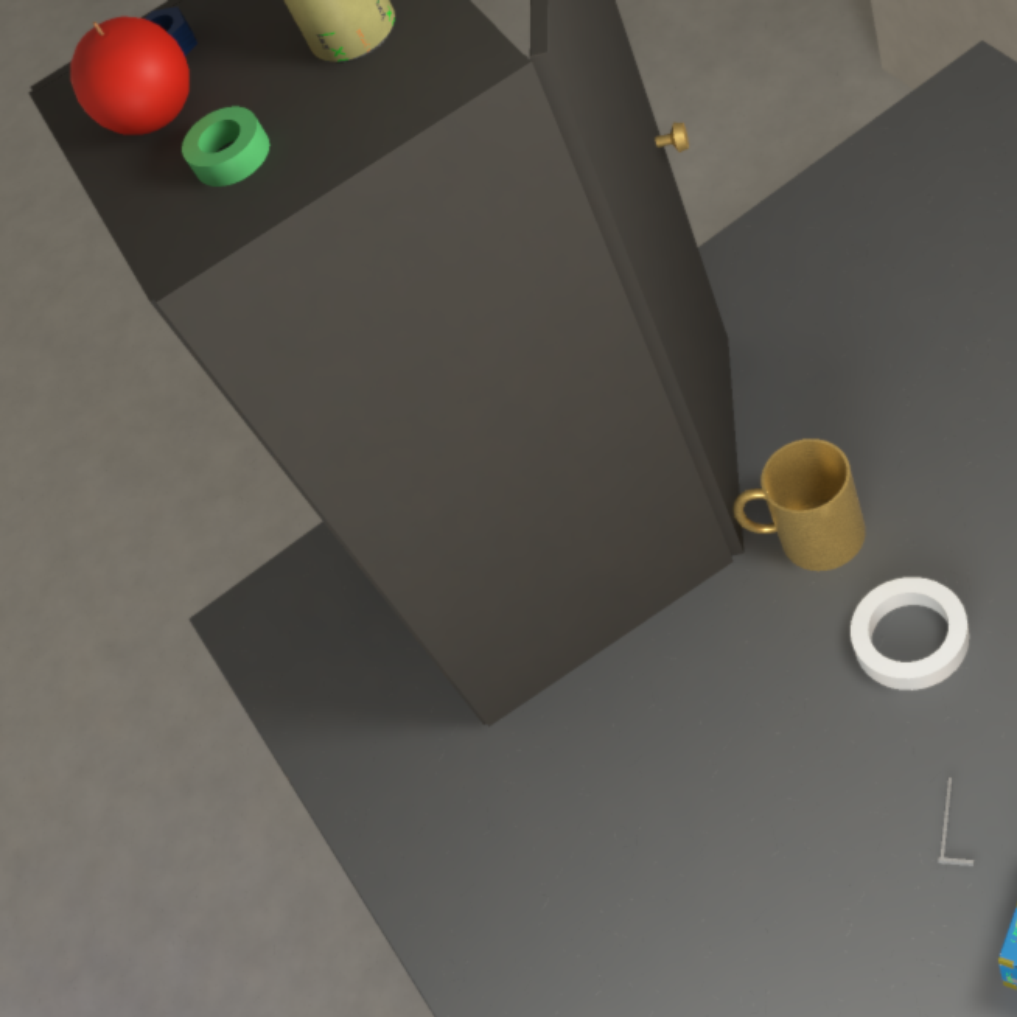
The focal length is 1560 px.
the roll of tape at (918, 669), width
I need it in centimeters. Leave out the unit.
11
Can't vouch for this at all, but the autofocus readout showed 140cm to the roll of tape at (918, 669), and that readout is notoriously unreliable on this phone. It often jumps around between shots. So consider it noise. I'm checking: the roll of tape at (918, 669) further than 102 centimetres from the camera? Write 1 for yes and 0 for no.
1
